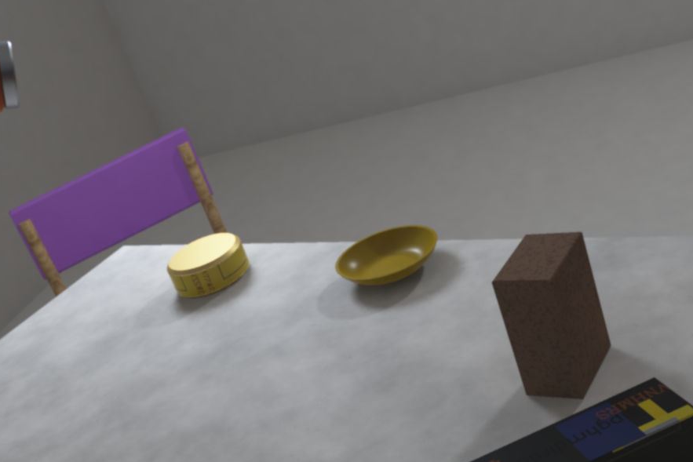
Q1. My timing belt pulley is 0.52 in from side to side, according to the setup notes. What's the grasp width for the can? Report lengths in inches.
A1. 3 in

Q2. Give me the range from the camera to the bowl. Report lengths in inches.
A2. 35 in

